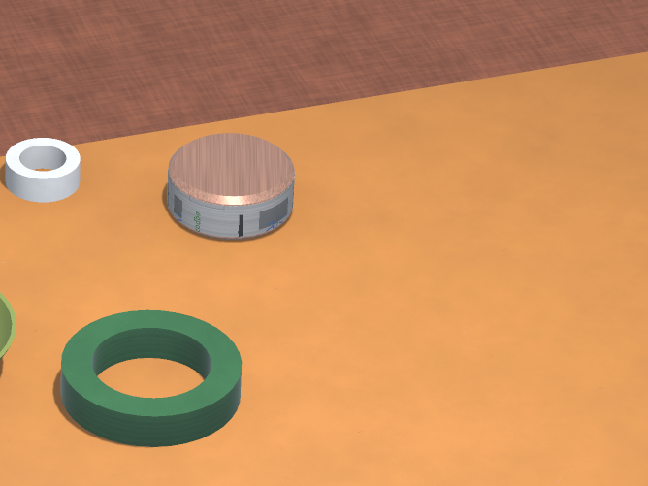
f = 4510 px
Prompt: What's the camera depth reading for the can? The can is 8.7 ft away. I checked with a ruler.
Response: 8.7 ft.

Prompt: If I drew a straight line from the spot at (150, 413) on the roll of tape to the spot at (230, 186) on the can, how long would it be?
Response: 0.7 ft.

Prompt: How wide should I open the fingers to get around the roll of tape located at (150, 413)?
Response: 0.3 ft.

